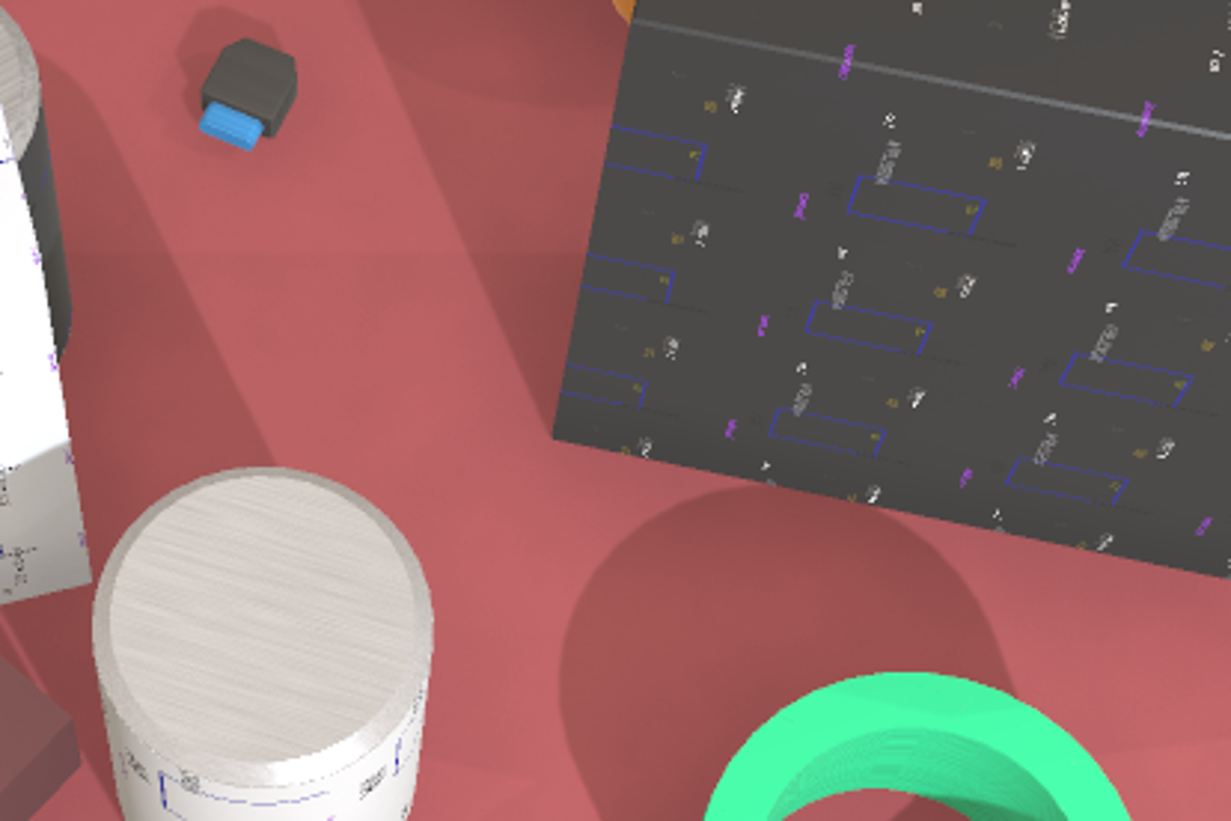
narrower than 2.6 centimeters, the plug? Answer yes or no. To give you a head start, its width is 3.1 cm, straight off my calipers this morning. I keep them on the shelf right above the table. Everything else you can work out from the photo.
no

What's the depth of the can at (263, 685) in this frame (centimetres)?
88.8 centimeters

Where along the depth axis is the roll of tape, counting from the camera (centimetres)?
99.4 centimeters

